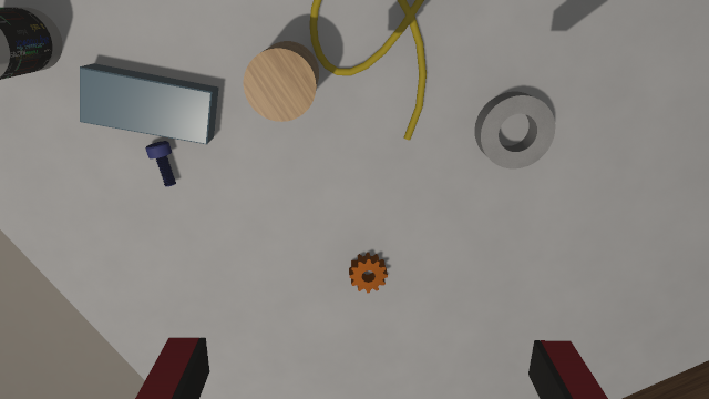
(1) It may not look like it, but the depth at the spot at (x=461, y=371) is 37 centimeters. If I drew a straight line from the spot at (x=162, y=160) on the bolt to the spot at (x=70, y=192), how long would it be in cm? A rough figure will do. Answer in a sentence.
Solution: Measured point to point, the spot at (x=162, y=160) on the bolt and the spot at (x=70, y=192) are 7 centimeters apart.
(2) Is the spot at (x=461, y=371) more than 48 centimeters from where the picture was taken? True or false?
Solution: false
